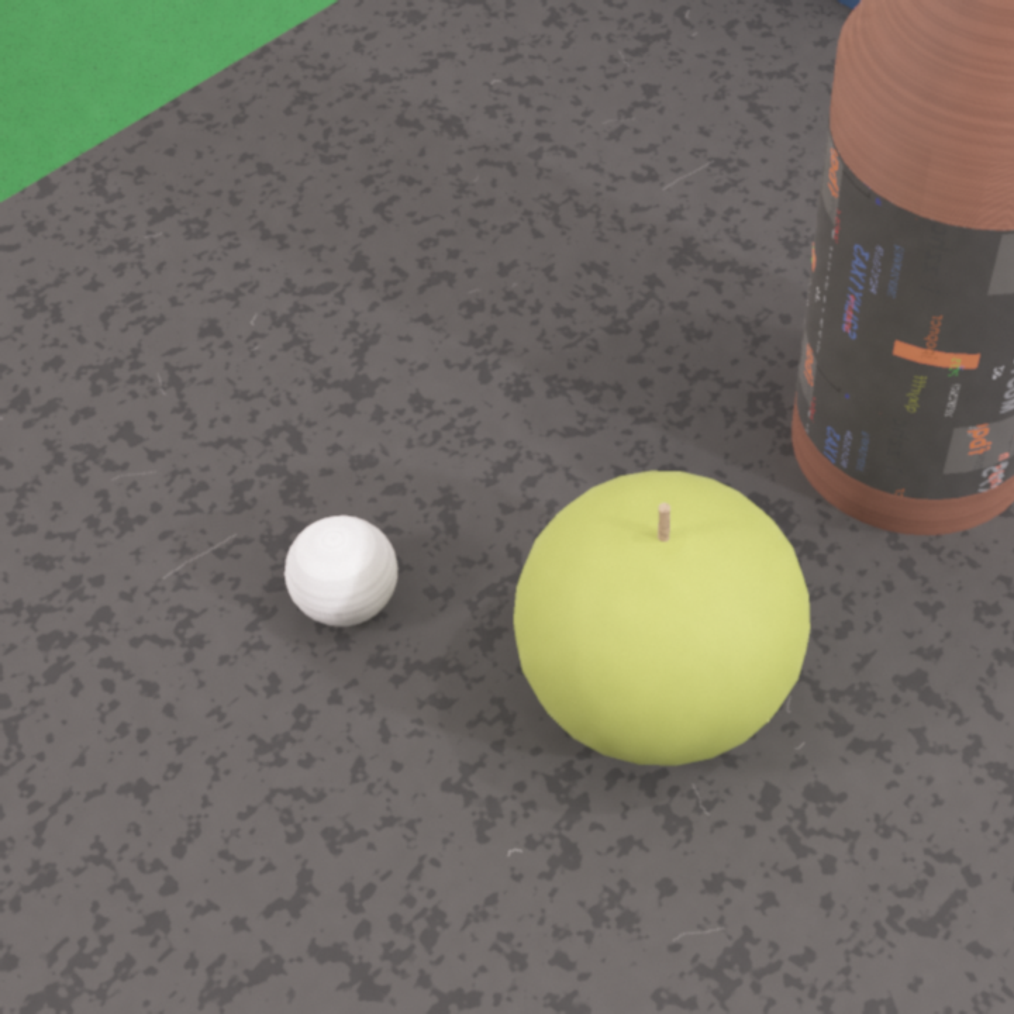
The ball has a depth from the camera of 362 mm.
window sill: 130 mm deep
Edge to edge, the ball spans 25 mm.
